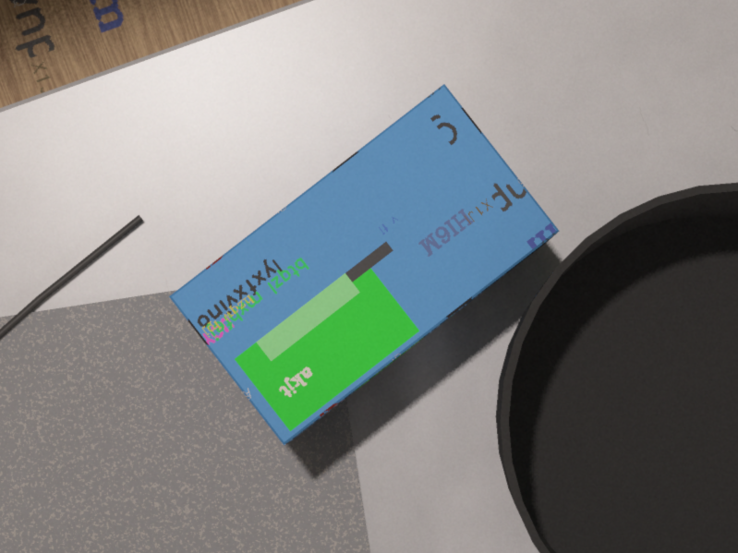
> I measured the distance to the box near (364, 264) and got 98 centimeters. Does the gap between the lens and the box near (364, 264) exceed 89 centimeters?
yep
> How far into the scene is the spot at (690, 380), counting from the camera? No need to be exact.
approximately 106 centimeters
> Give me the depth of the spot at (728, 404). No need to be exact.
approximately 106 centimeters
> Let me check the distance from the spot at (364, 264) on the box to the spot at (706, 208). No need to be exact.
approximately 16 centimeters
